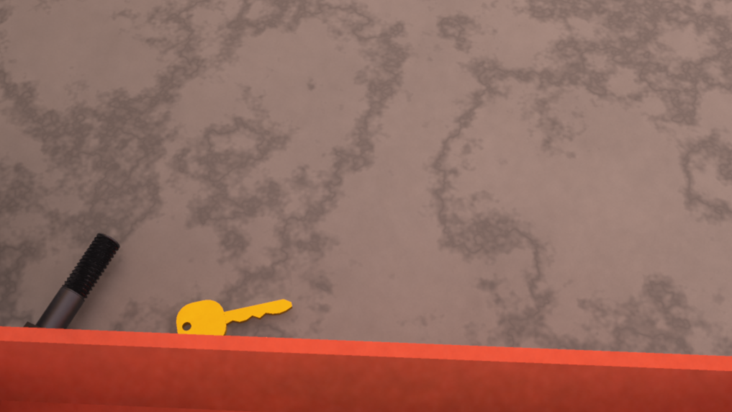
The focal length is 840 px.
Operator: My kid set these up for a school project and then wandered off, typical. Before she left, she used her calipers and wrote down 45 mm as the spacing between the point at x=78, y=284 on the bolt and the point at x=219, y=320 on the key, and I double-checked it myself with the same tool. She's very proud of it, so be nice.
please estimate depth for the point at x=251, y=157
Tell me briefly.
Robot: It's 295 mm away.
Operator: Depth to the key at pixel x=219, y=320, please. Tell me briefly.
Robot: The camera is 262 mm from the key at pixel x=219, y=320.
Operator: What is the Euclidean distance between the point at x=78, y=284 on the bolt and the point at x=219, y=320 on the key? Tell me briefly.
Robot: It comes to 45 mm.
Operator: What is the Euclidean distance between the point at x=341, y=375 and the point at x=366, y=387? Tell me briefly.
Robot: It comes to 11 mm.
